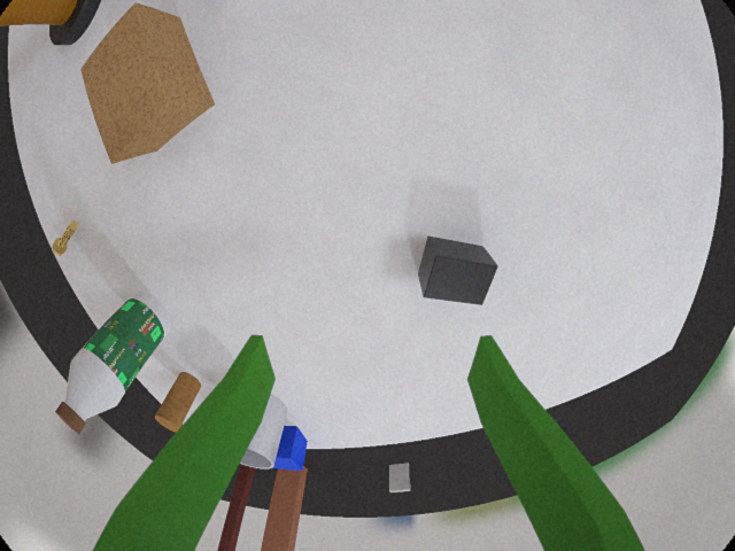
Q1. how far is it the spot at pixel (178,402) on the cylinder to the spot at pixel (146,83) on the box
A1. ~33.5cm

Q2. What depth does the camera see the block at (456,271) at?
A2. ~17.6cm

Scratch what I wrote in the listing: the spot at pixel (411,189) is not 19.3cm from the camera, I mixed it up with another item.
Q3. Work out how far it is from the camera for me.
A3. ~18.4cm

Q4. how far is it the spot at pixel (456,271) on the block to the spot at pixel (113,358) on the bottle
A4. ~29.8cm

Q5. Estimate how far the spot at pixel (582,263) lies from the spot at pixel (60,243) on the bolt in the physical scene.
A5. ~58cm

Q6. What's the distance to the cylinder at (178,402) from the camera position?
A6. ~26.7cm

